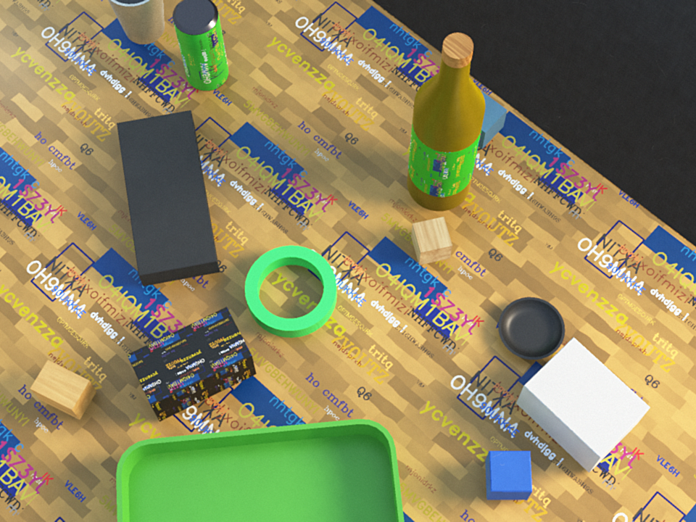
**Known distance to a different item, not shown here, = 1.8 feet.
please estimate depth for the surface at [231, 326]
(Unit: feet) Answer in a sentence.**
The camera depth at the surface at [231, 326] is 4.4 feet.

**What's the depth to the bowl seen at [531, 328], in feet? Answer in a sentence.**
The distance between the lens and the bowl seen at [531, 328] is 4.6 feet.

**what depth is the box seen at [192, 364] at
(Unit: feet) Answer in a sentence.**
The range from the camera to the box seen at [192, 364] is 4.3 feet.

